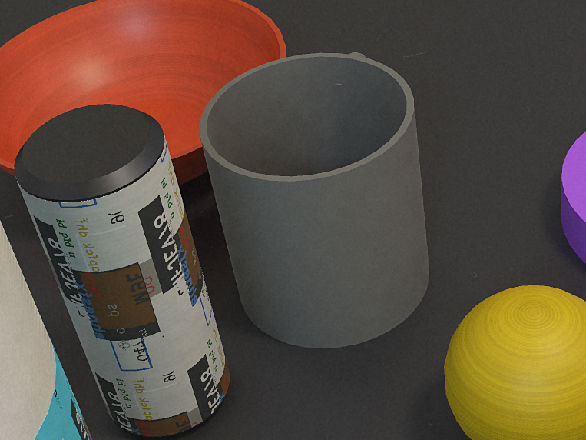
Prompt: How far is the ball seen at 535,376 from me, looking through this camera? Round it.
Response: Depth: 38 cm.

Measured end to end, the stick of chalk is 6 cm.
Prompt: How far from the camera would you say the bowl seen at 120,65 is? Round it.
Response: Maybe 65 cm.

